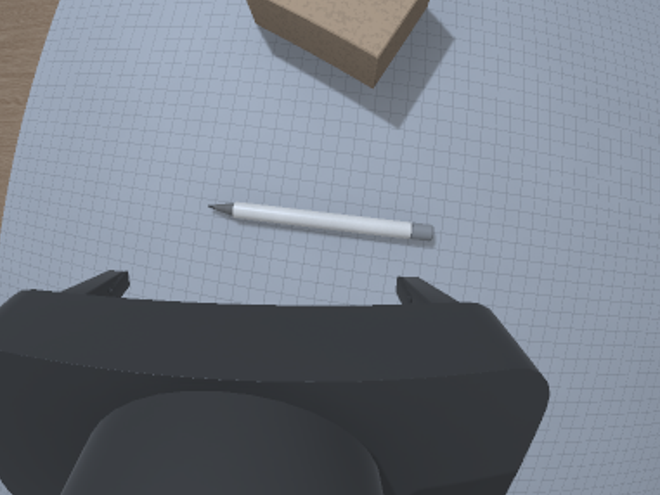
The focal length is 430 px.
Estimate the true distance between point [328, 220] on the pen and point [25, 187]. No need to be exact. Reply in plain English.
They're about 0.2 meters apart.
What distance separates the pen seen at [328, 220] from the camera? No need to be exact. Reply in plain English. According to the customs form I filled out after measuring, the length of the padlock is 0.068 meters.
It's roughly 0.22 meters from the lens.
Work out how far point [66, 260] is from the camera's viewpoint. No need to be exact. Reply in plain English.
Roughly 0.23 meters from the viewpoint.
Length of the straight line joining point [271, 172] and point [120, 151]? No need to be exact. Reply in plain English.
Roughly 0.09 meters in a straight line.
